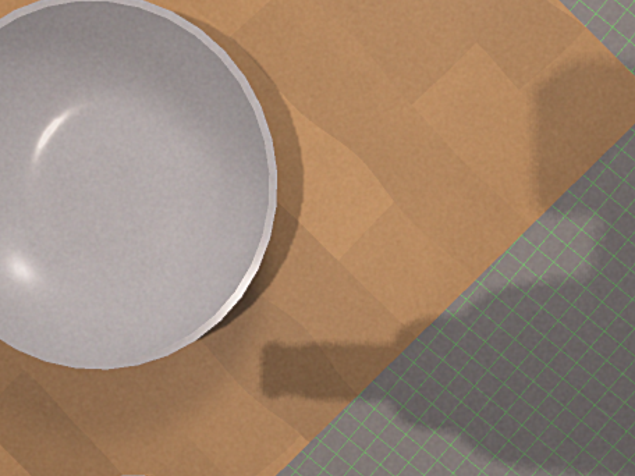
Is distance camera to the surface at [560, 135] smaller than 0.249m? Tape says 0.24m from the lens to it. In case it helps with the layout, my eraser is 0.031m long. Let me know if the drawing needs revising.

yes

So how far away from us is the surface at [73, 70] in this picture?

about 0.25m

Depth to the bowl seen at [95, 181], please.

about 0.256m

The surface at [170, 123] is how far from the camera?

about 0.253m

